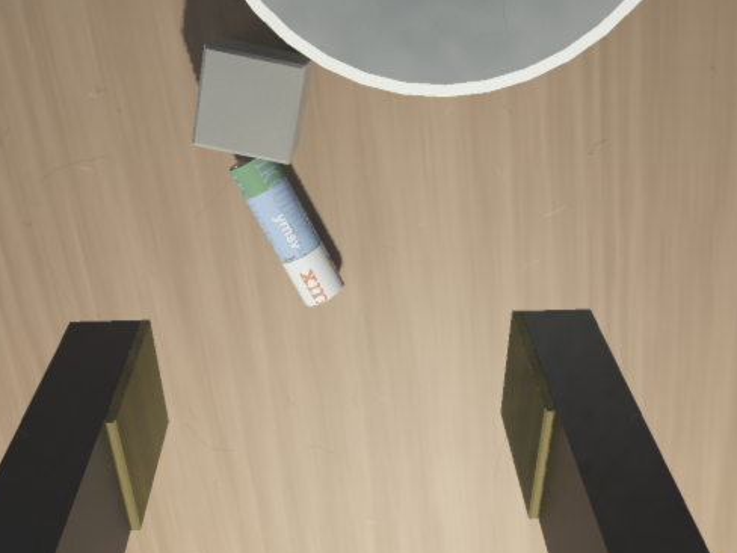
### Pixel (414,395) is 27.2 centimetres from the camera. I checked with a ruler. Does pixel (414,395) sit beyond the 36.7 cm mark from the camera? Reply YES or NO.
NO

